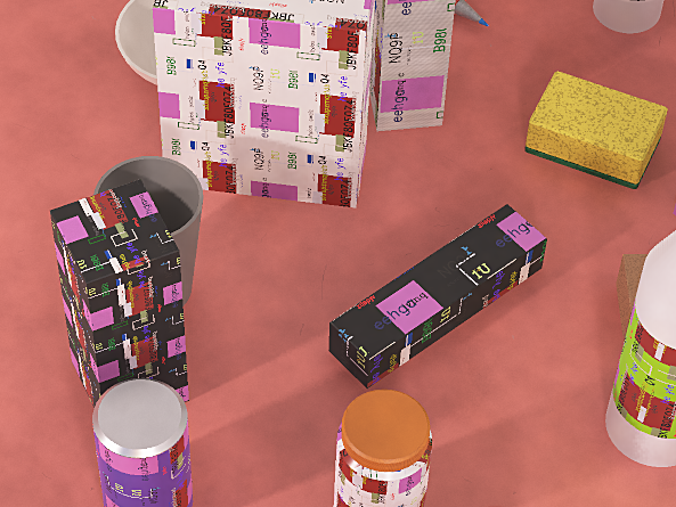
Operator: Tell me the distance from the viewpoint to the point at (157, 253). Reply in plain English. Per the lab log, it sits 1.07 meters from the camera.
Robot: The z-distance from the camera to the point at (157, 253) is 1.07 meters.
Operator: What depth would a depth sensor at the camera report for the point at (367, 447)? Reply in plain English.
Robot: The camera sees the point at (367, 447) at a depth of 1.06 meters.
